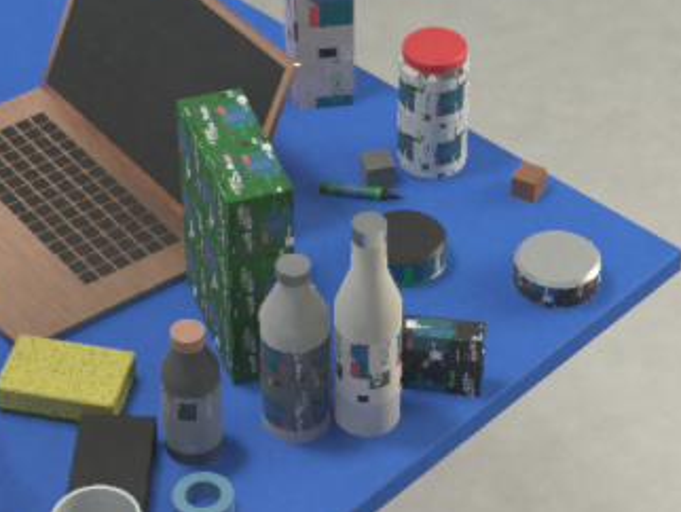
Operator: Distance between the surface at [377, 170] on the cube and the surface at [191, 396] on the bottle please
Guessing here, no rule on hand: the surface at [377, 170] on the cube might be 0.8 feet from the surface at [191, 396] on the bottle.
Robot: approx. 1.4 feet
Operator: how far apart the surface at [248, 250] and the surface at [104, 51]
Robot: approx. 1.4 feet
